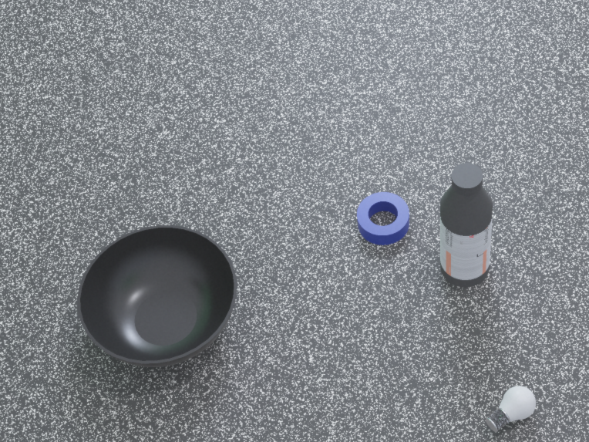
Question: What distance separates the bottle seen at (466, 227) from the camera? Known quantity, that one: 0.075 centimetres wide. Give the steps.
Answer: 0.075 centimetres can't be right, so I'll go by the picture.
True size ≈ 5.0 cm
Opposite edges: (440, 225), (491, 225)
Apparent size = 491 - 440 = 51 px
Focal length ≈ 1360 px
Depth = focal length · true size / apparent size = 1360 · 5.0 / 51 = 133.3 cm
